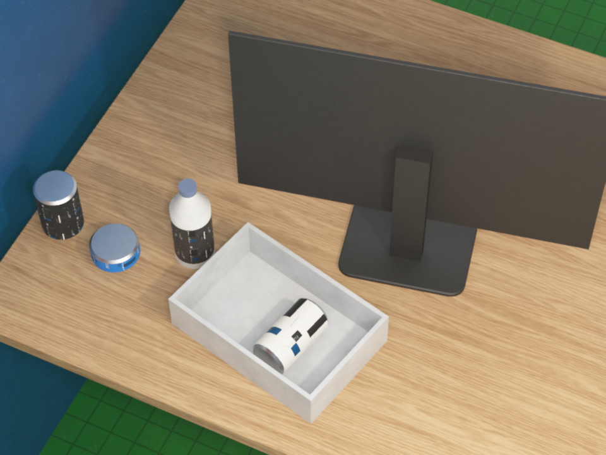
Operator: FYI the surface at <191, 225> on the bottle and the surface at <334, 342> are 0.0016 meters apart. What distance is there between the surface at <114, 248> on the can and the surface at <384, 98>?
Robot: 0.57 meters
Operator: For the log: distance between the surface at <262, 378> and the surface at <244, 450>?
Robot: 0.85 meters
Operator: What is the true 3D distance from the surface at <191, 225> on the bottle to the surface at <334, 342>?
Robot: Roughly 0.3 meters. The 0.0016 meters figure must have the wrong number or unit.
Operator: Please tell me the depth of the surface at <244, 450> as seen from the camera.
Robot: 3.26 meters
